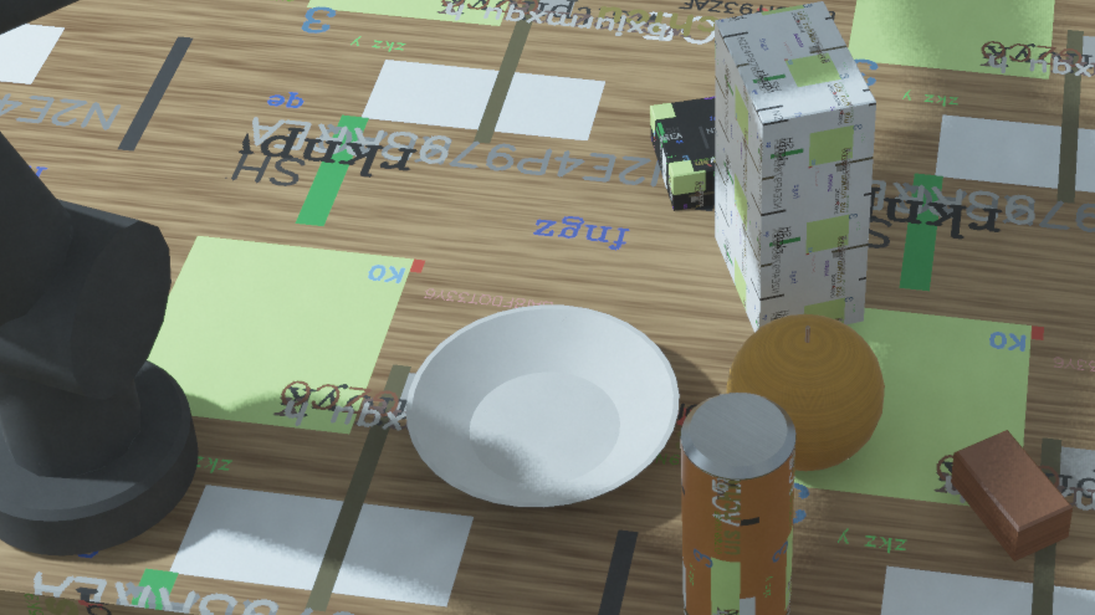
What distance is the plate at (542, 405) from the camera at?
123.3 cm.
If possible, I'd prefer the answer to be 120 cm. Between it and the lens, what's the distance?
123.3 cm.
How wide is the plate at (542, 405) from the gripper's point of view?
14.3 cm.
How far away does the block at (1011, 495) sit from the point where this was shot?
116 cm.
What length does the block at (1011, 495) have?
6.5 cm.
